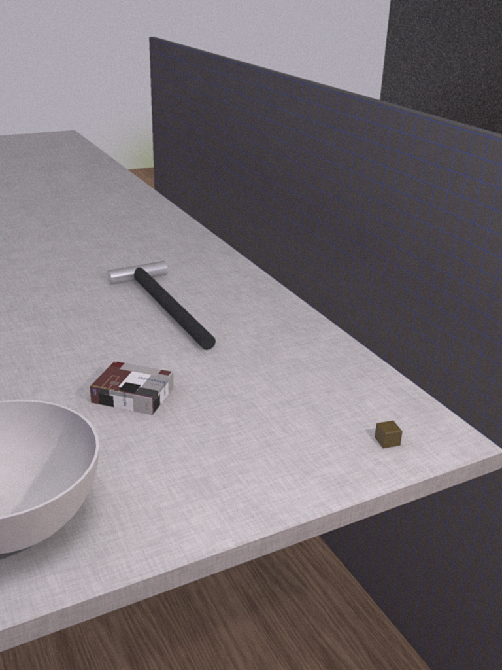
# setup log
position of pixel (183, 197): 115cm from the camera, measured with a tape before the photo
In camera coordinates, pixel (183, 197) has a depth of 115cm.
